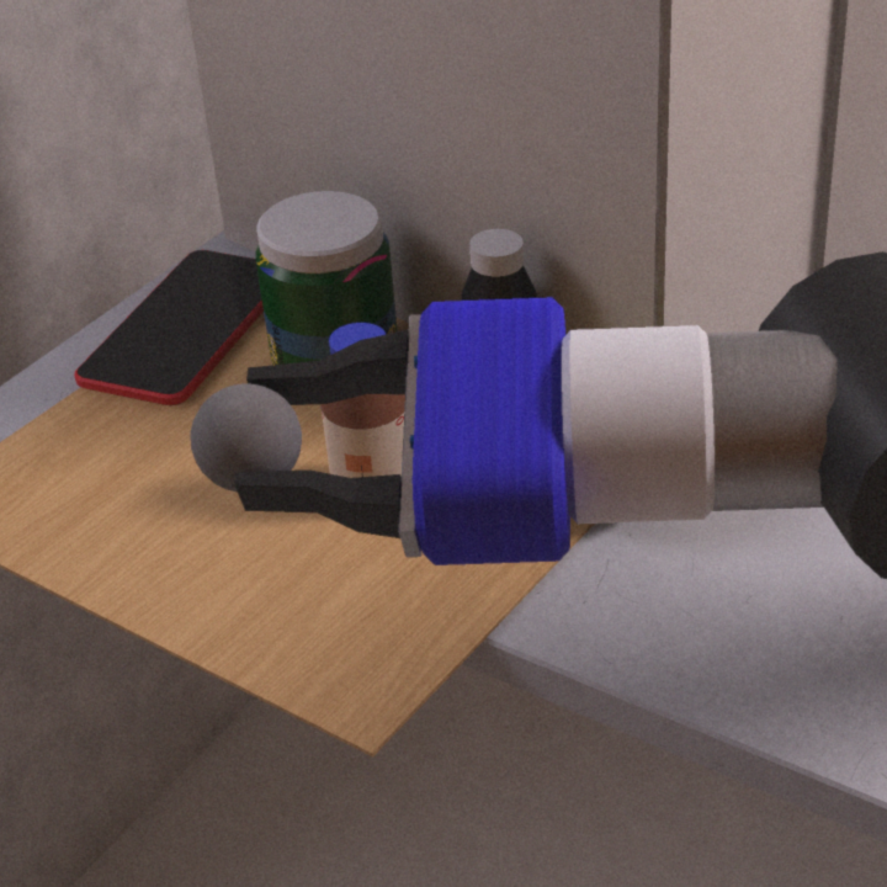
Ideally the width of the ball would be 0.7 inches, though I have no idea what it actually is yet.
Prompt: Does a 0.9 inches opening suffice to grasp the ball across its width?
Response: No

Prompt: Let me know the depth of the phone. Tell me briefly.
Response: Looks like 41.7 inches.

